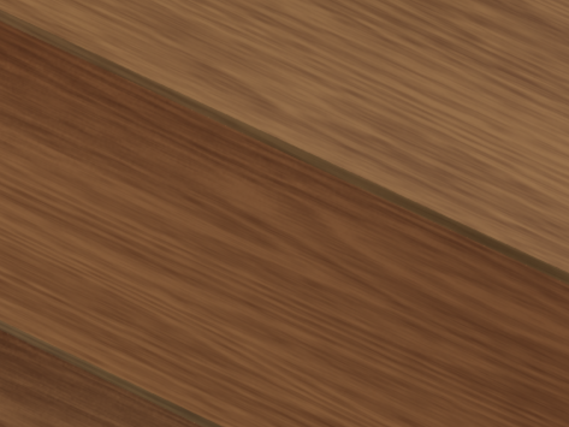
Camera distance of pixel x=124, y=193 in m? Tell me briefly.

The distance from the camera to pixel x=124, y=193 is 1.58 meters.

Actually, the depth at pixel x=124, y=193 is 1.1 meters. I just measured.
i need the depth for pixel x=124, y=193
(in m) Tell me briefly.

Seen from the camera, pixel x=124, y=193 lies at a depth of 1.1 meters.

